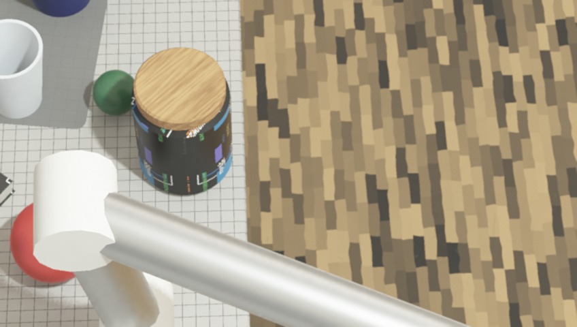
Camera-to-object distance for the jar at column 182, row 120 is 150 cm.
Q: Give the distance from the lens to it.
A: 150 cm
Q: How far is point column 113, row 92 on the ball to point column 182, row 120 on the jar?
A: approximately 14 cm
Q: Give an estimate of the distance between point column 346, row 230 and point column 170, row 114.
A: approximately 105 cm
